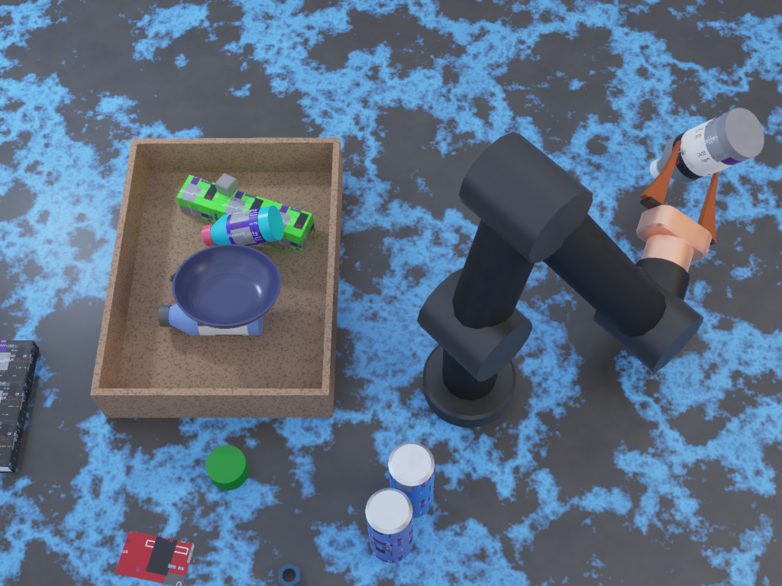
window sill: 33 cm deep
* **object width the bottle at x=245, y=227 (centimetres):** 4.6
